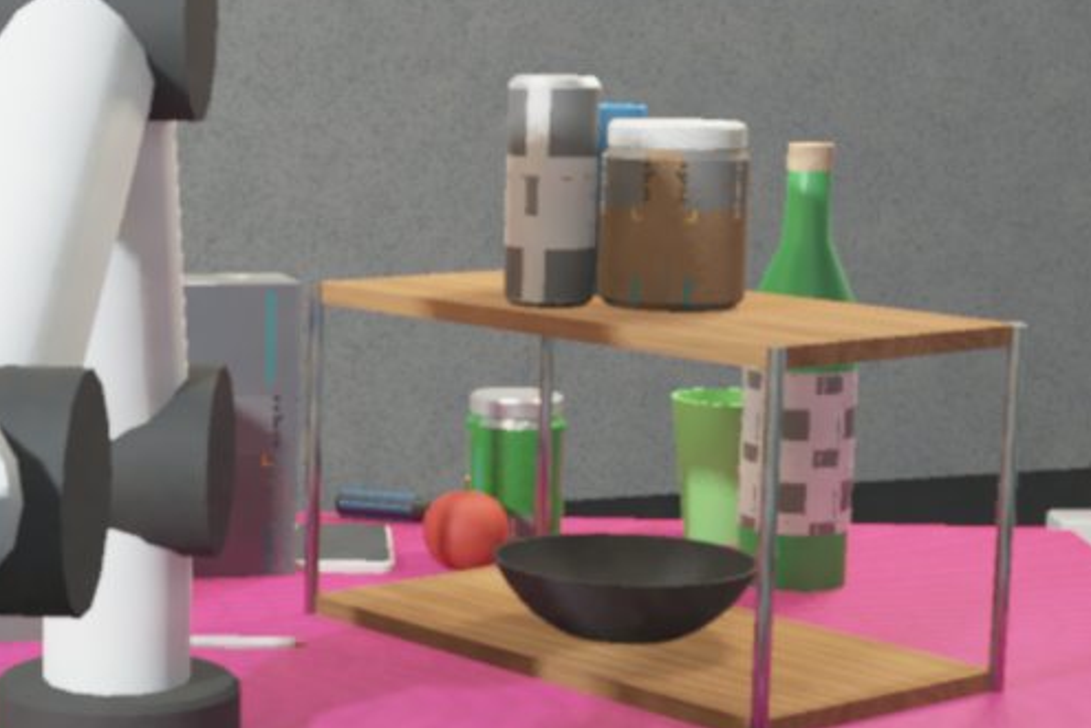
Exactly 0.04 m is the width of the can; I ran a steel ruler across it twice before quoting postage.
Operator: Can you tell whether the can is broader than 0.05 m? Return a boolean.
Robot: false
